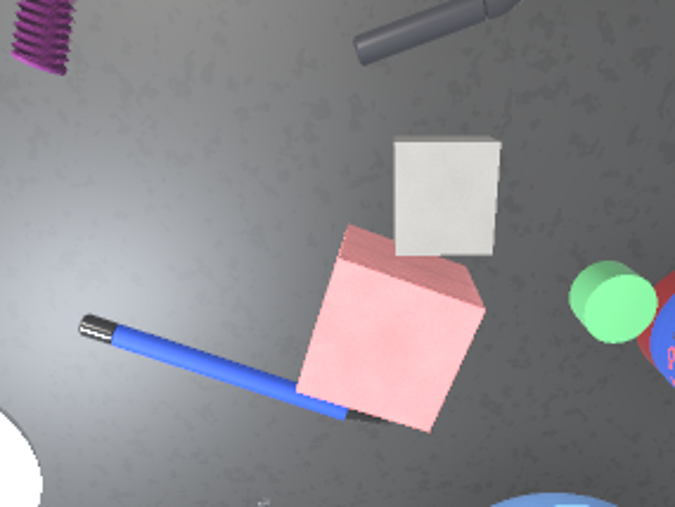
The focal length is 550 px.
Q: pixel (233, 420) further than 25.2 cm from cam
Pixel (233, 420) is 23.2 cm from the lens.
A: no
